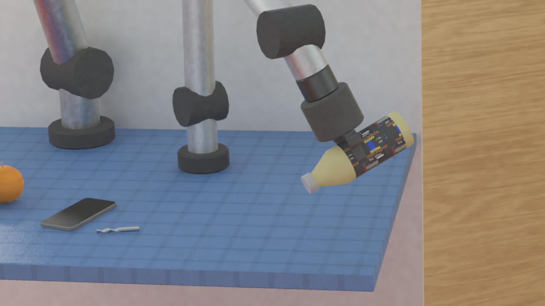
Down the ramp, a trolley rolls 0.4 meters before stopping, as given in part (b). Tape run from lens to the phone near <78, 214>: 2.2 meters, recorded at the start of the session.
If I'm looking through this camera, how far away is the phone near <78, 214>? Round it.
2.2 meters

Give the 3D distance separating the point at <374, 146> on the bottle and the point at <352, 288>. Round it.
0.2 meters

